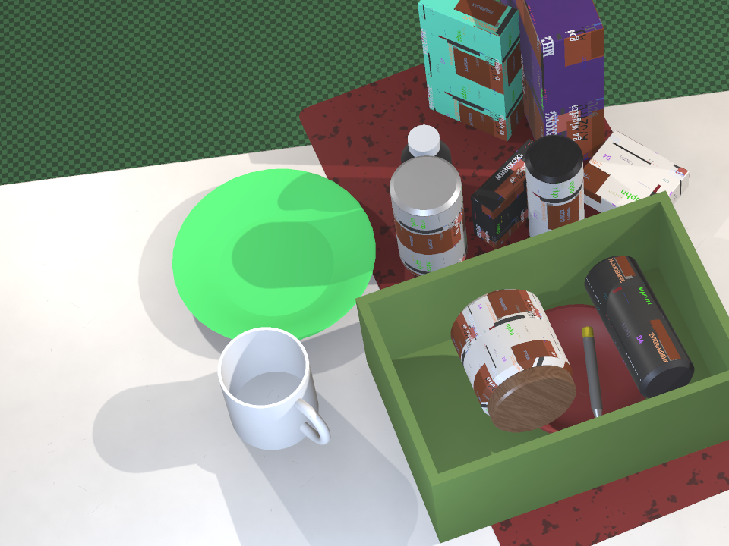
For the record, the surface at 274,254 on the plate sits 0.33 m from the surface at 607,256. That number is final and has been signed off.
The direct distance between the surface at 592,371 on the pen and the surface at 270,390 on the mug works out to 0.31 m.
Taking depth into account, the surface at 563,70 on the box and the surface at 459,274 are 0.22 m apart.
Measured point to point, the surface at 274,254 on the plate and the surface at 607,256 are 0.33 m apart.
